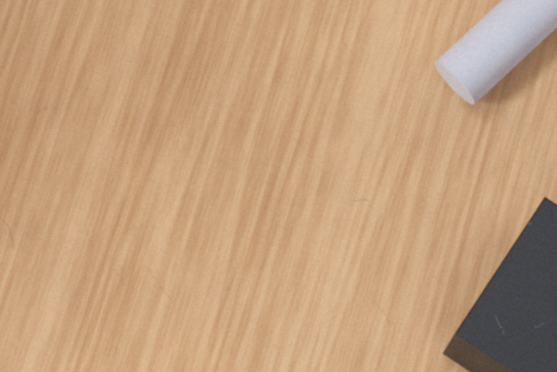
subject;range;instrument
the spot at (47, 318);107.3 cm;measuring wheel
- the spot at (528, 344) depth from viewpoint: 95.6 cm
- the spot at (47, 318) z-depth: 107.3 cm
